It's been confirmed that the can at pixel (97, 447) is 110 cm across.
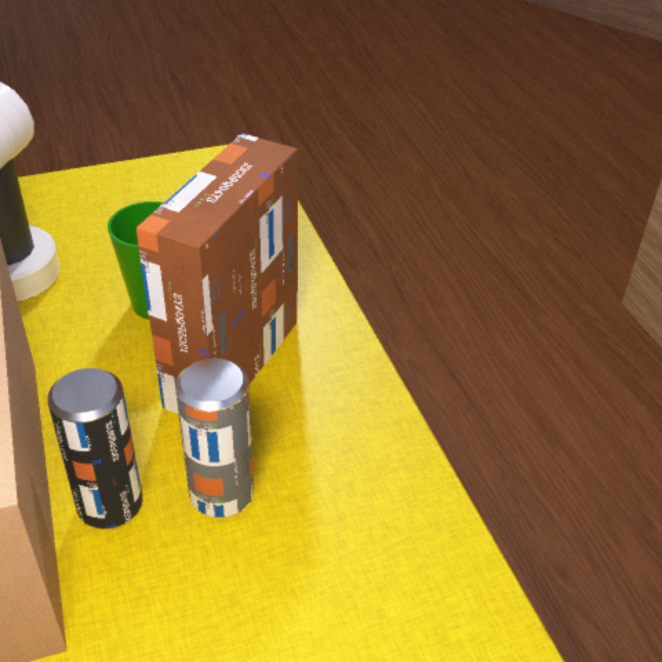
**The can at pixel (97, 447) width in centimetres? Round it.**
About 5 cm, going by the photo. Is 110 cm a typo?

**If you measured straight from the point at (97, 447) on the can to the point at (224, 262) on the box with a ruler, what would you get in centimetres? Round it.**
17 cm

